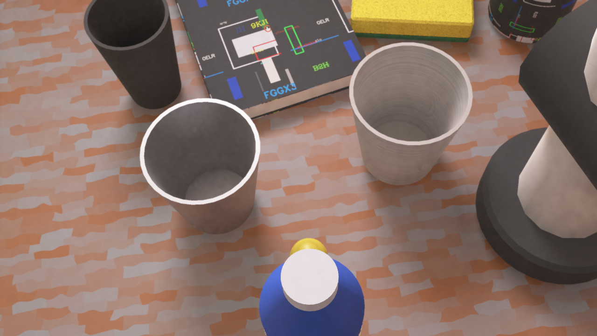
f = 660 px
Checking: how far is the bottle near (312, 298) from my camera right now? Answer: Around 33.6 cm.
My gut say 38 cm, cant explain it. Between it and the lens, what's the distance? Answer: Around 33.6 cm.
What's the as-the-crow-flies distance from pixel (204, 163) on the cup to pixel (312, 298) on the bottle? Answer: Around 25.3 cm.
